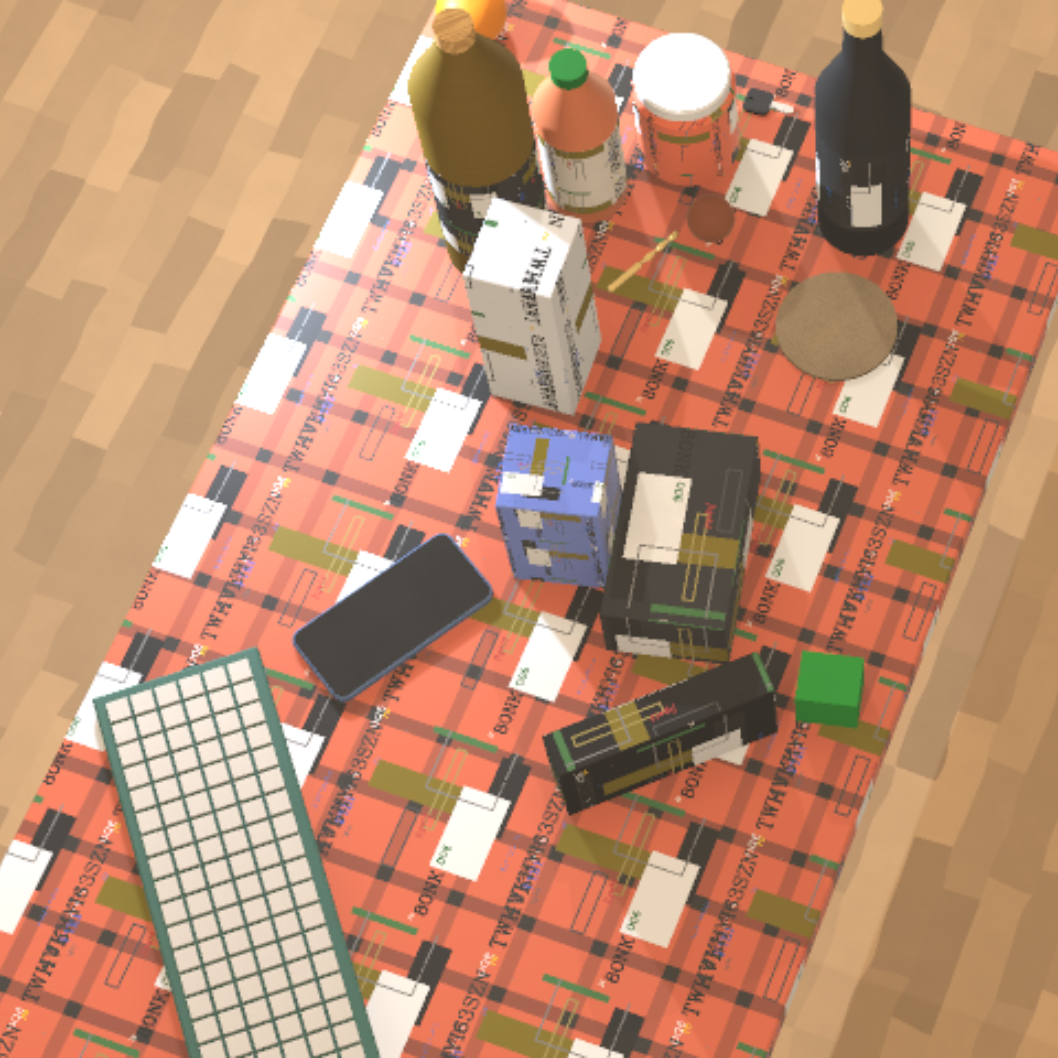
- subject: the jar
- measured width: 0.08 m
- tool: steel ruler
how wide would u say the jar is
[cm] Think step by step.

Actual size ≈ 8.0 cm (your figure)
No estimate is needed, so the answer is 8.0 cm.
